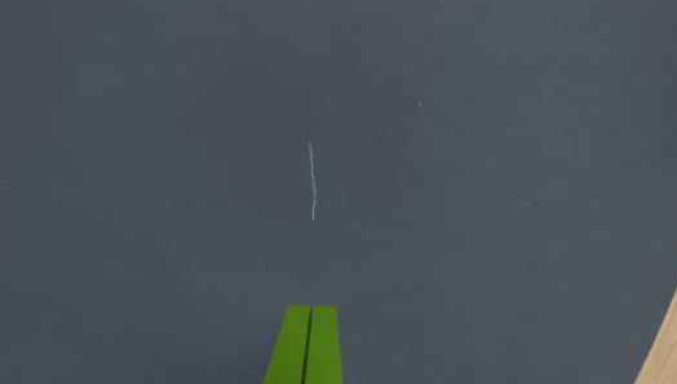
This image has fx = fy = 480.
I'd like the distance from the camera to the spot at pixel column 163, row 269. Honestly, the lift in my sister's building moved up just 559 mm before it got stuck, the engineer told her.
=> The camera is separated from the spot at pixel column 163, row 269 by 164 mm.
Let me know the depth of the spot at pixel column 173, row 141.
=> Along the camera's viewing axis, the spot at pixel column 173, row 141 is 145 mm out.
